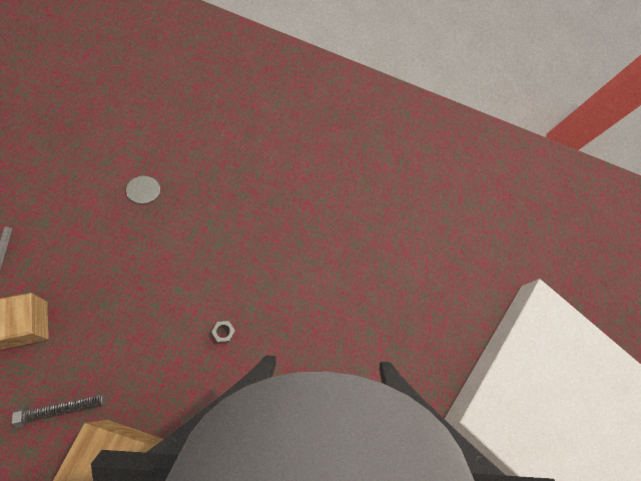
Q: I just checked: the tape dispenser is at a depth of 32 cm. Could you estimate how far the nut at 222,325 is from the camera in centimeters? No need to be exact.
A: Maybe 25 cm.
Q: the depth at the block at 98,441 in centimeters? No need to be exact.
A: Close to 18 cm.
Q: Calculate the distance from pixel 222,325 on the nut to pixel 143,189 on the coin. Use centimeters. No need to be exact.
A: Just about 12 cm.
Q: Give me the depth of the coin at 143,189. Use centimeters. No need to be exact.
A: I'd say 27 cm.
